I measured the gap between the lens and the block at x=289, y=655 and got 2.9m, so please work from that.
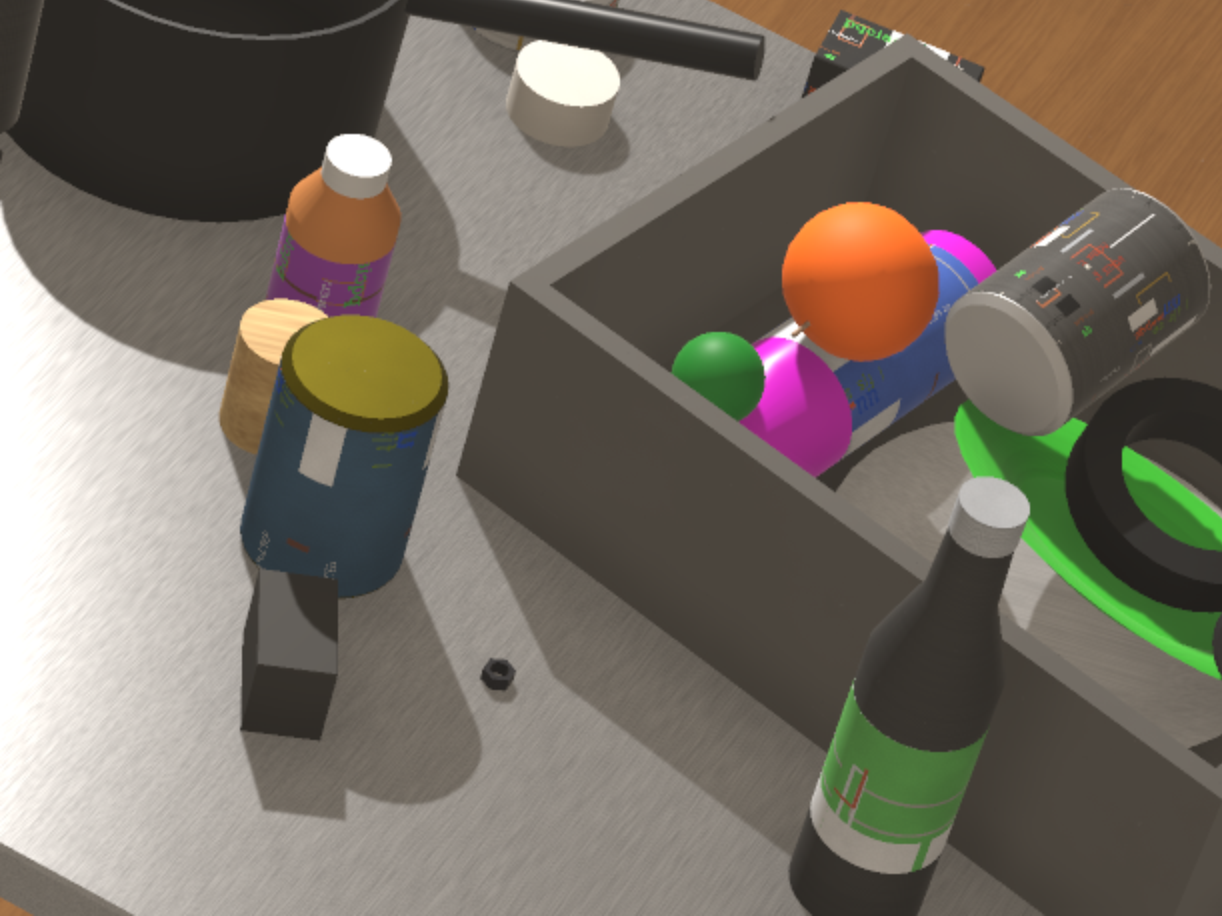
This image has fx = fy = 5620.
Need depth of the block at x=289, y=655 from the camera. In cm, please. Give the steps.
Distance: about 290.0 cm (your figure)
So the depth is 290.0 cm.
